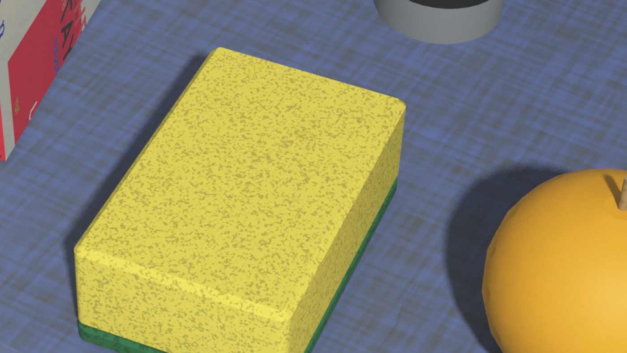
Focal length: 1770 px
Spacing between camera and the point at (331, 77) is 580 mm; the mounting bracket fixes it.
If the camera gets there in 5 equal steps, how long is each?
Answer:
116 mm.
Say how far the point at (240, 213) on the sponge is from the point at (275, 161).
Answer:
23 mm.
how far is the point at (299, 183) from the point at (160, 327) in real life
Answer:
56 mm.
